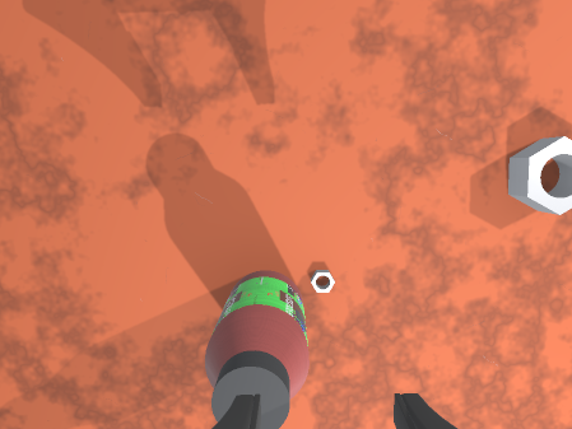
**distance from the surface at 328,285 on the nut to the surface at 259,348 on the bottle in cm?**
around 9.1 cm

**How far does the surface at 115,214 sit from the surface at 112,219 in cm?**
around 0.4 cm

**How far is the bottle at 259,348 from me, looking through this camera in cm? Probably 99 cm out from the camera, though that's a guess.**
around 16.3 cm

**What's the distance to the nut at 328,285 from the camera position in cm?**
around 24.6 cm

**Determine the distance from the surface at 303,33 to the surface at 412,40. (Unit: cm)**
around 6.4 cm

